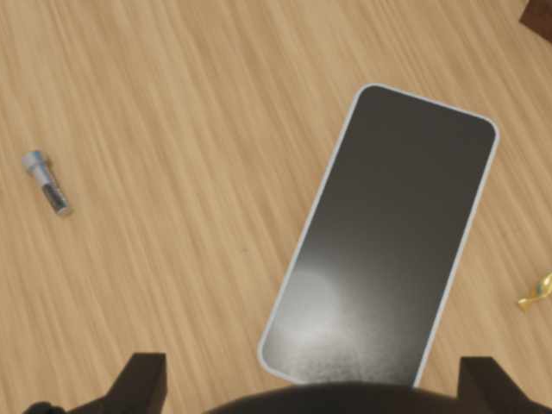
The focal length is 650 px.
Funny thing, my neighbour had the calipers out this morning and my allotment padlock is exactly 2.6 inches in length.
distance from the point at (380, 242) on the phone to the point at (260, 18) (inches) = 5.2
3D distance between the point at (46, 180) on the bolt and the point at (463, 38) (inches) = 8.5
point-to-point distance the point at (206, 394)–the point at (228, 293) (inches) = 1.8
